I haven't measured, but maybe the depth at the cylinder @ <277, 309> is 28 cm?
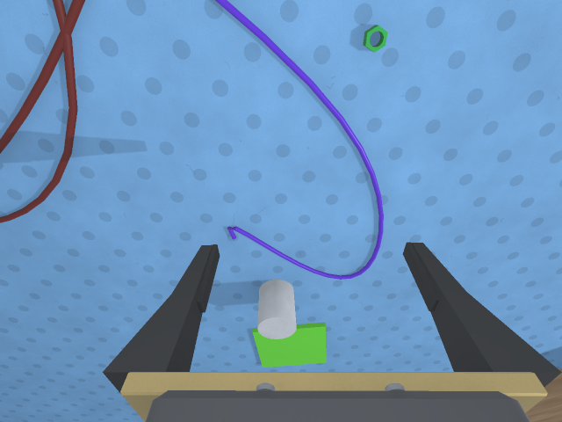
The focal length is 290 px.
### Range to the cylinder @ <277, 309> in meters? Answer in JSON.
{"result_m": 0.291}

